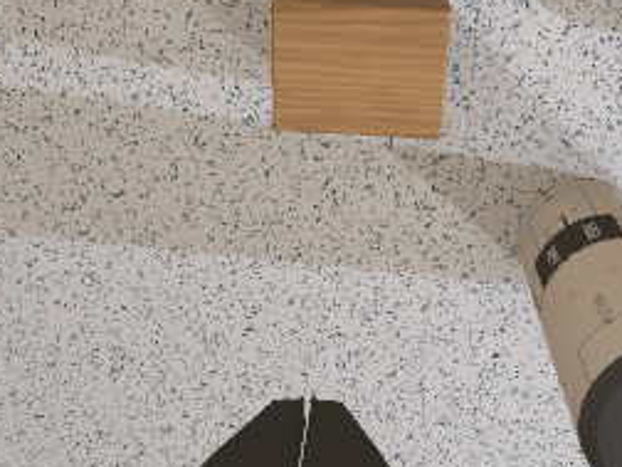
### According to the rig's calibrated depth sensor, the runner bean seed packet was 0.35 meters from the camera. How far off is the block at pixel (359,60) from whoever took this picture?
The block at pixel (359,60) is at a depth of 0.24 meters.

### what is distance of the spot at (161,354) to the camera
The distance between the lens and the spot at (161,354) is 0.36 meters.

